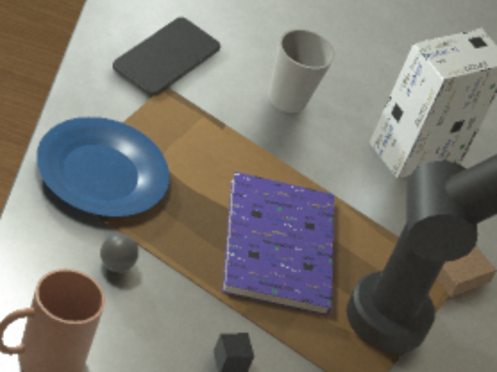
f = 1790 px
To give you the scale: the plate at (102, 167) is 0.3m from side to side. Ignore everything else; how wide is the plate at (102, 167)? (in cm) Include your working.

Physical size = 30.0 cm (your figure)
No estimate is needed, so the answer is 30.0 cm.
